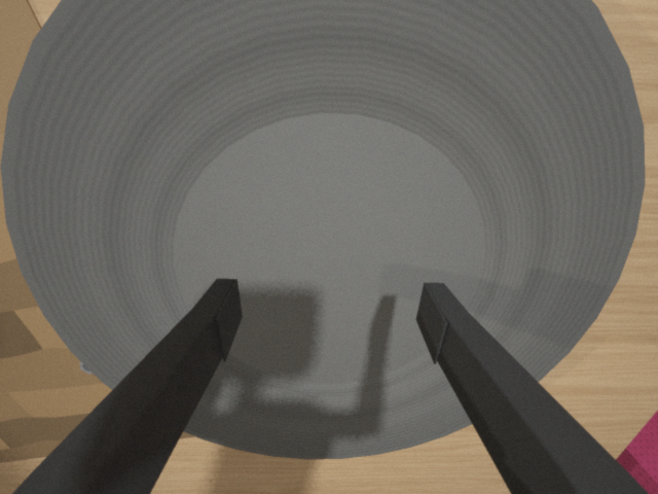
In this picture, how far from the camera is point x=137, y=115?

~4.1in.

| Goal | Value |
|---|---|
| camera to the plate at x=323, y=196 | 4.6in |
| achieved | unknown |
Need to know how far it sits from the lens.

~5in.

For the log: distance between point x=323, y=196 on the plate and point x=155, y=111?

~2.7in.

